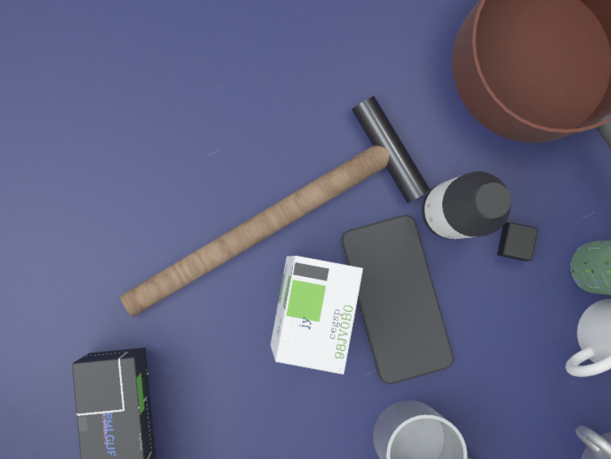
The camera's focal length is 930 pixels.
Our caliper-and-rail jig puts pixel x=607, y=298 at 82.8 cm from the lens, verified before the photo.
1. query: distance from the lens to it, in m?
That's 0.828 m.
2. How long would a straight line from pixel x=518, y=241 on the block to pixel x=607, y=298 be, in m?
Straight line: 0.099 m.
